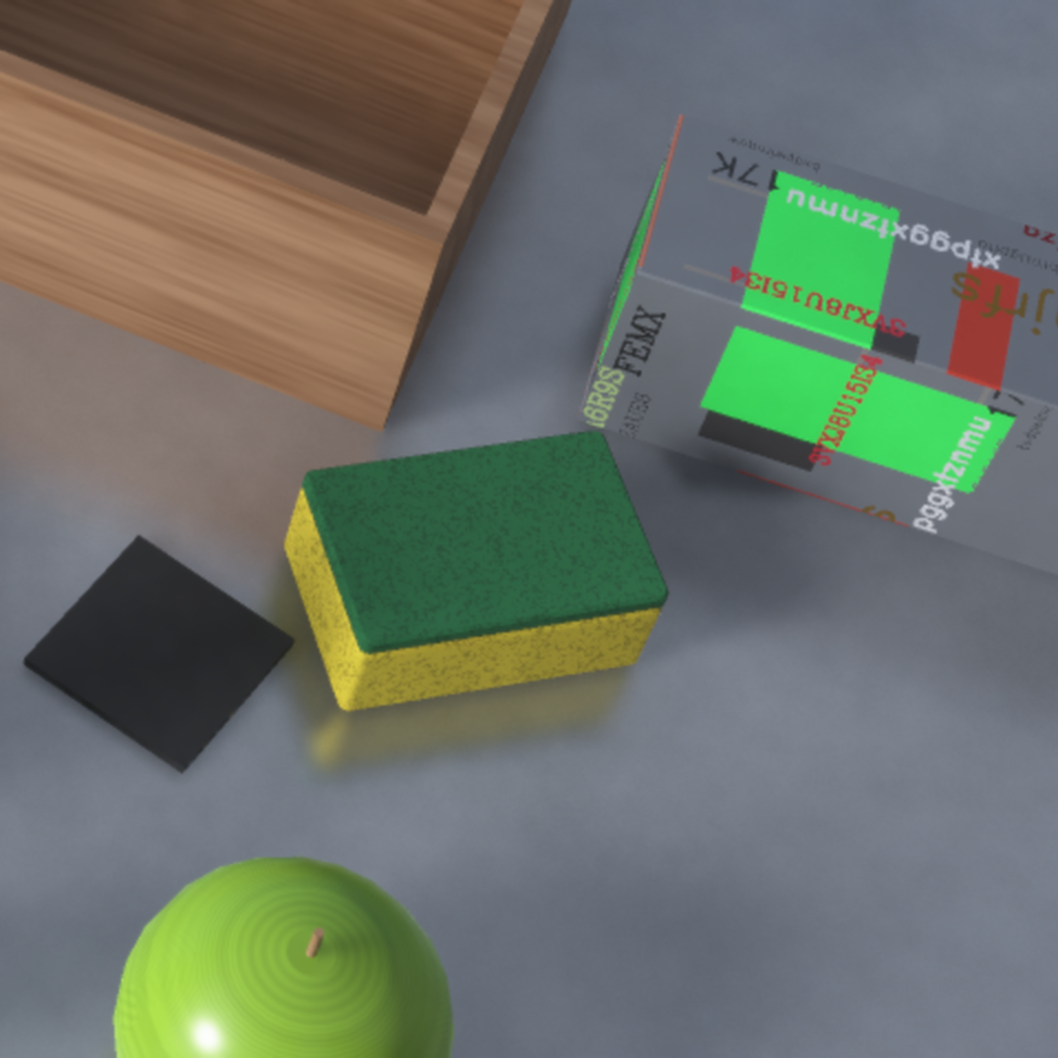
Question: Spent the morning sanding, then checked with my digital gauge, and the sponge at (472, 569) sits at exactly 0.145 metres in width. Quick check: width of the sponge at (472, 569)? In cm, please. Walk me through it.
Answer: Actual size ≈ 14.5 cm, as given
No estimate is needed, so the answer is 14.5 cm.
